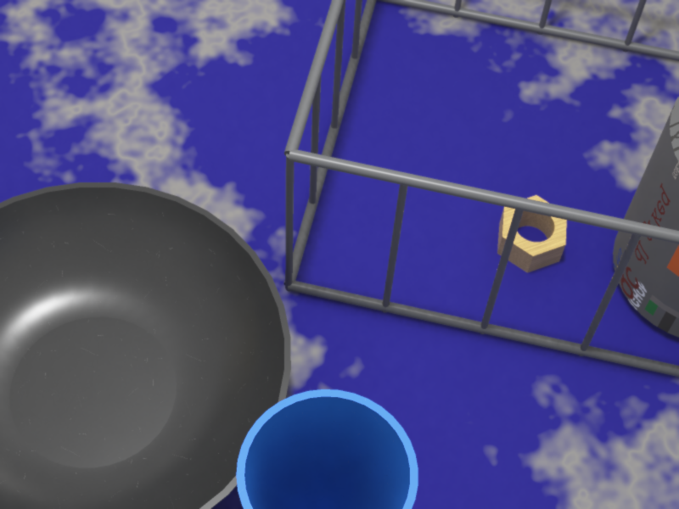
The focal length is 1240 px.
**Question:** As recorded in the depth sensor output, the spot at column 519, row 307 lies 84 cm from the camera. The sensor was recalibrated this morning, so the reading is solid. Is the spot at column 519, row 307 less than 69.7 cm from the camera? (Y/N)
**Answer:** N

